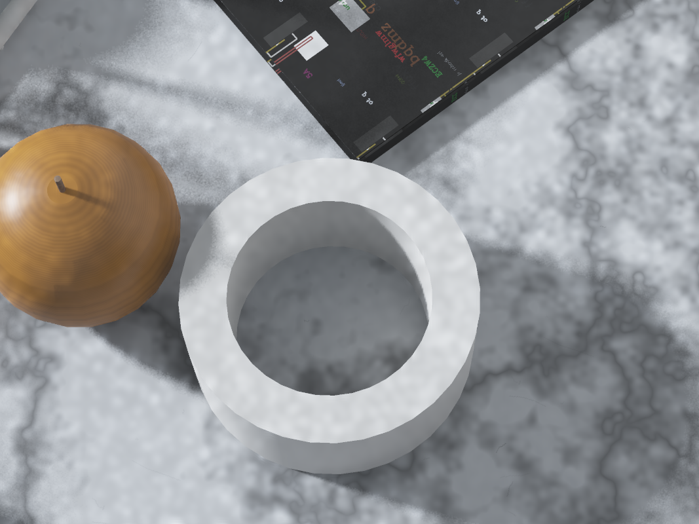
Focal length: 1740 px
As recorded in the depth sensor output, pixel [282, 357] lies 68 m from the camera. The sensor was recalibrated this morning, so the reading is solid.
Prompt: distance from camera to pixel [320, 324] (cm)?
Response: Maybe 68.6 cm.

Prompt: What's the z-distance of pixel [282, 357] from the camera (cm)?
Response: About 68.2 cm, going by the photo. Is 68 m a typo?

